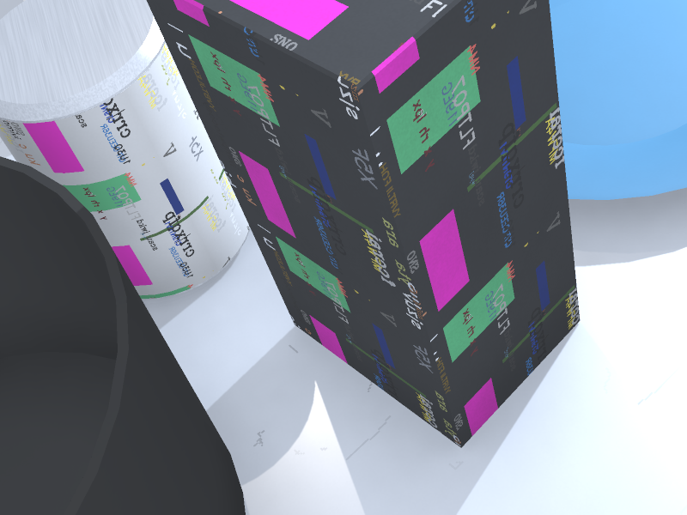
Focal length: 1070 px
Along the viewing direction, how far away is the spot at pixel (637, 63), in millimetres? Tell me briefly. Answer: Approximately 452mm.
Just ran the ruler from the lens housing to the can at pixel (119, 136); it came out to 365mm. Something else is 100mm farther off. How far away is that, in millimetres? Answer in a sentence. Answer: That would be 465mm.
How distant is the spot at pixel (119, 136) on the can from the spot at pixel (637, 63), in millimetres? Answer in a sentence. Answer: It comes to 222mm.
